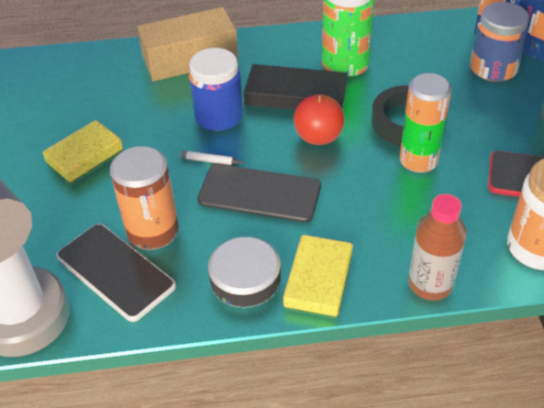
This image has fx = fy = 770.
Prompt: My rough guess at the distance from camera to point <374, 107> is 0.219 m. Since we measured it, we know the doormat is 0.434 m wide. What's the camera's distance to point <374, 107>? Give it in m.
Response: 1.106

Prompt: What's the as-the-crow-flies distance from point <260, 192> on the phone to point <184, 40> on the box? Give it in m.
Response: 0.294

